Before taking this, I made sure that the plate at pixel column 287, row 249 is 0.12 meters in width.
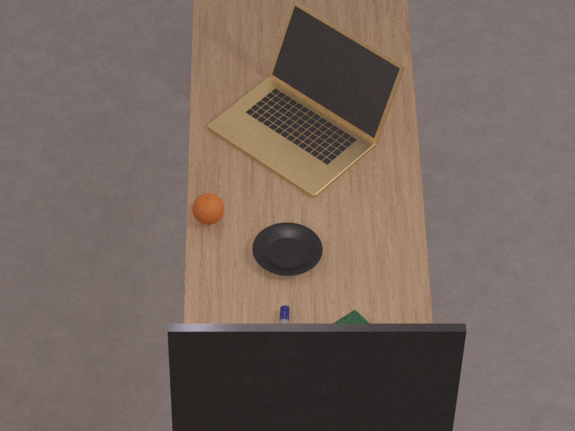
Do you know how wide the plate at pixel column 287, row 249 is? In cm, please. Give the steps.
Actual size = 12.0 cm (as stated)
No estimate is needed, so the answer is 12.0 cm.
